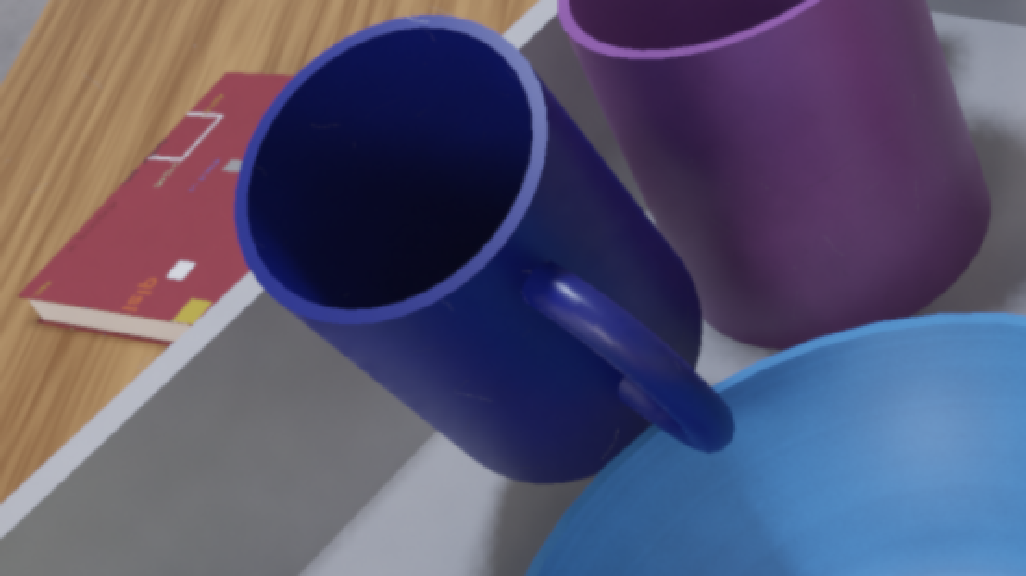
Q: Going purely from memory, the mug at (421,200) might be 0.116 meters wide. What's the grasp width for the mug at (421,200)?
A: roughly 0.066 meters
